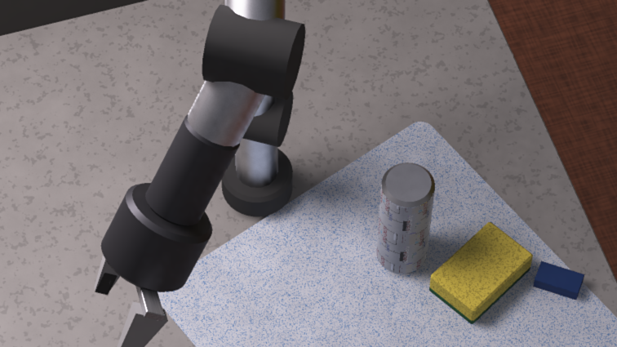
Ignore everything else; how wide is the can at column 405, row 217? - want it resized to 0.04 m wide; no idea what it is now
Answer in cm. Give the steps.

Distance ≈ 195.9 cm
Endpoints: (378, 216), (430, 220)
Apparent span = sqrt((430 - 378)^2 + (220 - 216)^2) = 52 px
Focal length ≈ 1970 px
Real span = distance * apparent span / focal length = 195.9 * 52 / 1970 = 5.2 cm
